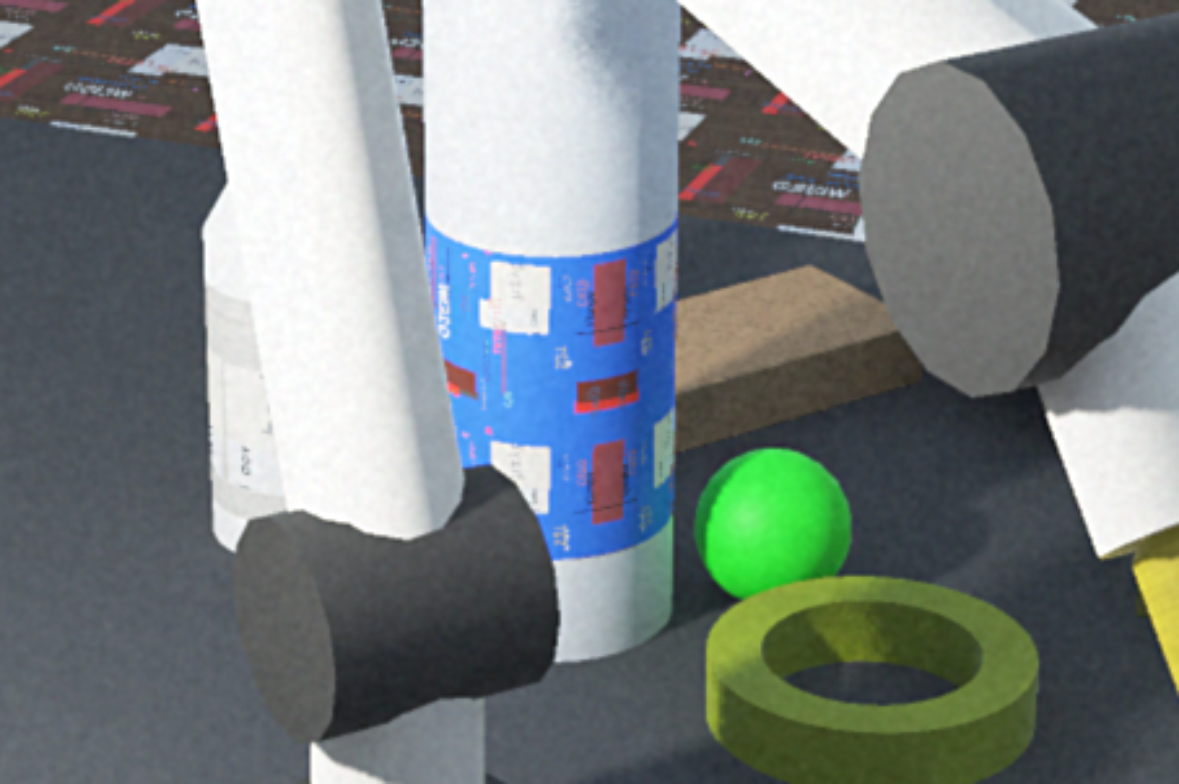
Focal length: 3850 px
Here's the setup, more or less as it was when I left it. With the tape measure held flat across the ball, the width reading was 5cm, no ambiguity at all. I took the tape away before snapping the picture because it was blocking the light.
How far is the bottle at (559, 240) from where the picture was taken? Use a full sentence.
The distance between the lens and the bottle at (559, 240) is 121cm.
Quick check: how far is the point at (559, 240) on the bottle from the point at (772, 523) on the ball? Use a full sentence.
The segment joining the point at (559, 240) on the bottle and the point at (772, 523) on the ball has a length of 13cm.
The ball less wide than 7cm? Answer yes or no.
yes
